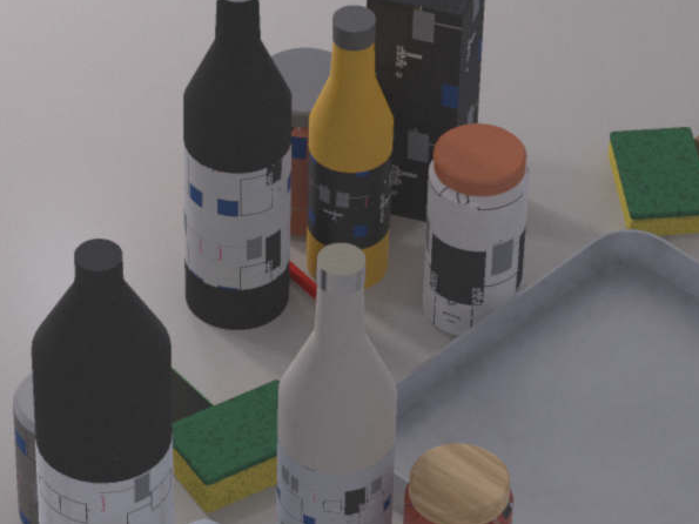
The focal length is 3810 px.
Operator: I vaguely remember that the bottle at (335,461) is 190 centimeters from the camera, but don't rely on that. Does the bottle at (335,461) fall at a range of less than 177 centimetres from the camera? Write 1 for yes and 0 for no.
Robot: 0
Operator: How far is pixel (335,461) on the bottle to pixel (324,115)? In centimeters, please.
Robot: 35 centimetres
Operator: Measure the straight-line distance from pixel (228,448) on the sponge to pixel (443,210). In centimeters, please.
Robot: 23 centimetres
